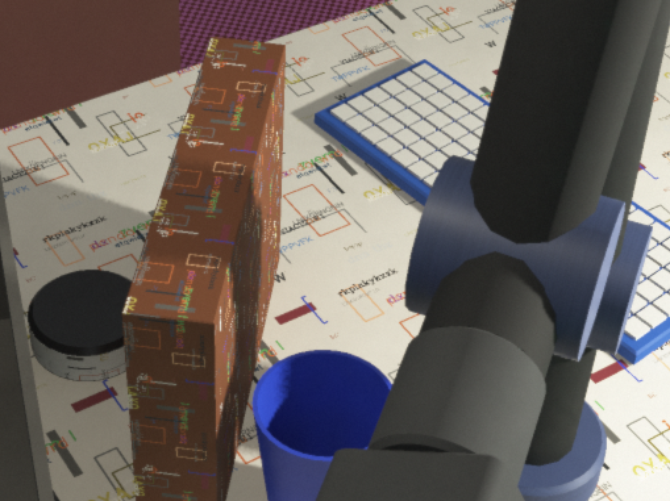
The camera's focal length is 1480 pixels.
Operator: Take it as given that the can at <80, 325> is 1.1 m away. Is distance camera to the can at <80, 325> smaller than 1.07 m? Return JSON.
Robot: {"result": false}
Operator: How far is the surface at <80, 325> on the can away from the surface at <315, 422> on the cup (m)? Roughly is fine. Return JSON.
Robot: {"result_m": 0.21}
